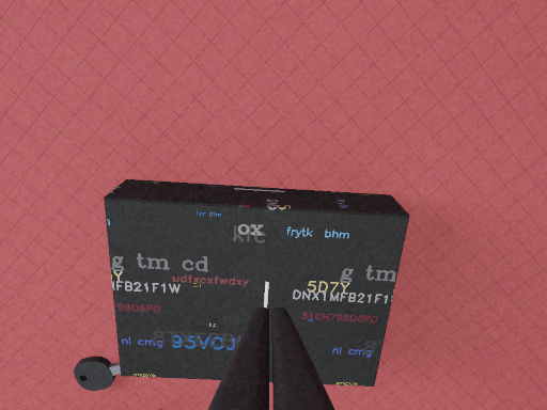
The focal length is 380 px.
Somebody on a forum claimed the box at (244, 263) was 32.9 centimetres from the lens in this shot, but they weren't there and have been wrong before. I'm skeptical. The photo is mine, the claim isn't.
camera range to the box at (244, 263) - 15.5 centimetres.
